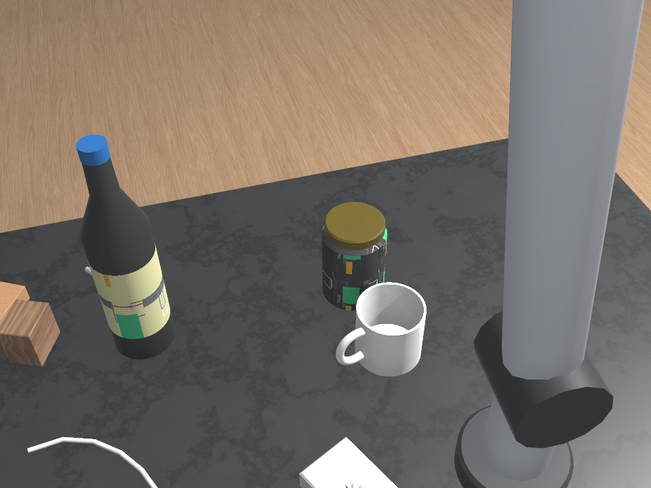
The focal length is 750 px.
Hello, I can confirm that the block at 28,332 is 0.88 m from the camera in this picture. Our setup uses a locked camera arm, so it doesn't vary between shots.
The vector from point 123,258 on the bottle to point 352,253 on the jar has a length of 0.268 m.
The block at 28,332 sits 0.88 m from the camera.
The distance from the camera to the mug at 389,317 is 0.948 m.
